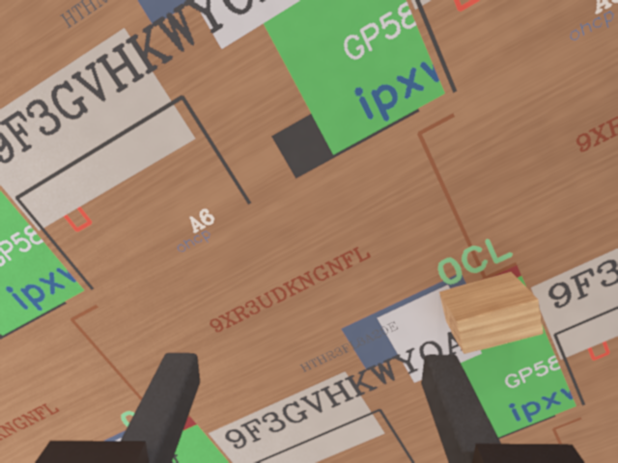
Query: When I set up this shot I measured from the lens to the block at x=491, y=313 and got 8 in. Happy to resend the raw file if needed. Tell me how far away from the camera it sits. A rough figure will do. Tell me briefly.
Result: It's 8 in away.
